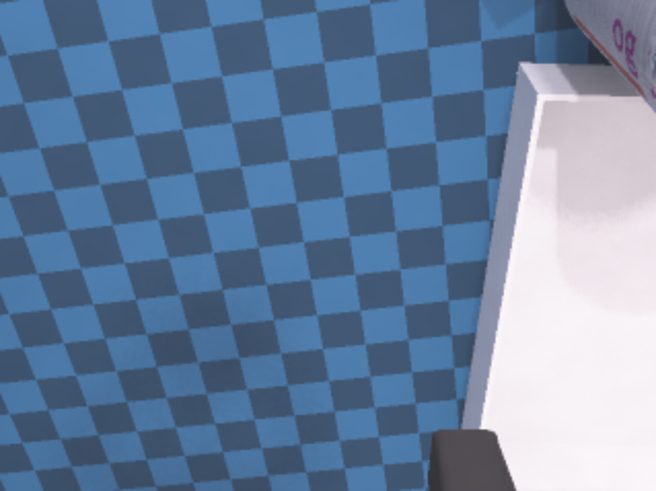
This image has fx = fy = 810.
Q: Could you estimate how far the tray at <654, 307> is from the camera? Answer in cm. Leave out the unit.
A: 39.6
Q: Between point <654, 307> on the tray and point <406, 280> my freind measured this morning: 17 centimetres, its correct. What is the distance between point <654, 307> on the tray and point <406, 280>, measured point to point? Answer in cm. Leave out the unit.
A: 17
